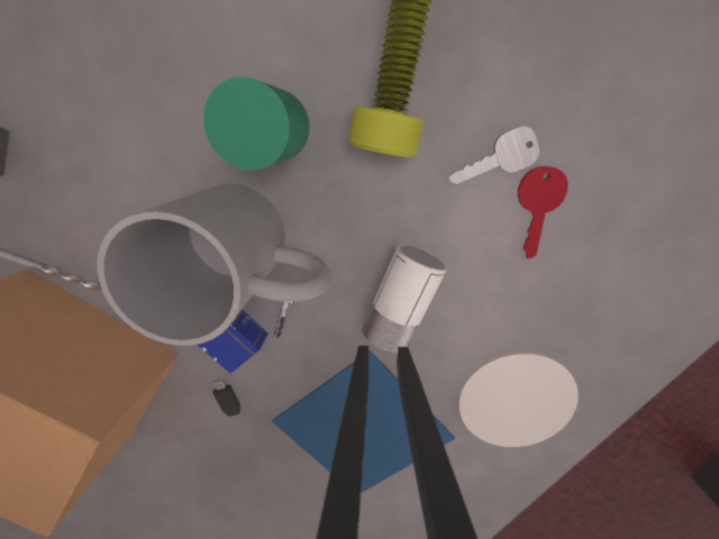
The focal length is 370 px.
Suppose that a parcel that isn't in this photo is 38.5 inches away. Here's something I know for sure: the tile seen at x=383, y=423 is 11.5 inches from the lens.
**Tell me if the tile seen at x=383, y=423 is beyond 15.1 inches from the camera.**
No

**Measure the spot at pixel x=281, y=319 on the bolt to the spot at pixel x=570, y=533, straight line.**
74.8 inches

